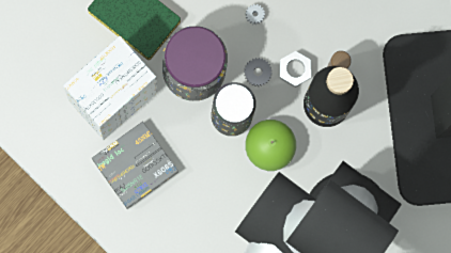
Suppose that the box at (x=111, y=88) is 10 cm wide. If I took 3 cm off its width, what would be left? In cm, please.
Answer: 7 cm
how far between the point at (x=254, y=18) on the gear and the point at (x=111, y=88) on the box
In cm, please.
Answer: approx. 26 cm
